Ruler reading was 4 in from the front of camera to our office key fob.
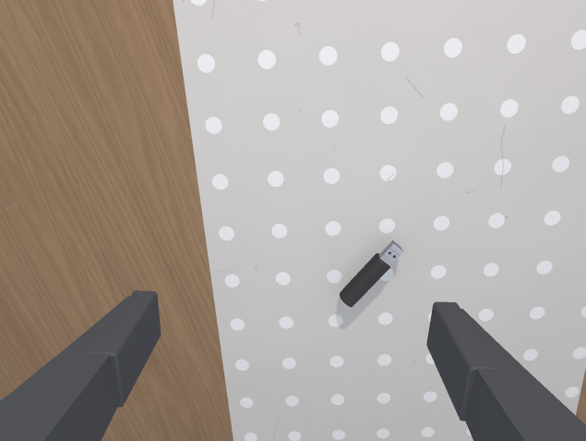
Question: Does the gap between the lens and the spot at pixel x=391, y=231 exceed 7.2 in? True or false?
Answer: True.

